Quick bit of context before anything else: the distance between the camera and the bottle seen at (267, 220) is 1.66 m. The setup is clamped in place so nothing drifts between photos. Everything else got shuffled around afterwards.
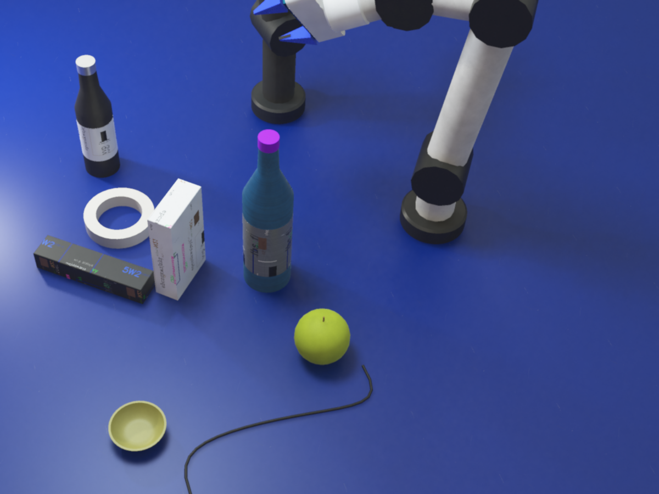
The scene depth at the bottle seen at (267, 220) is 1.66 m.
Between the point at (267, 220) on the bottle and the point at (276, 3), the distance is 0.36 m.
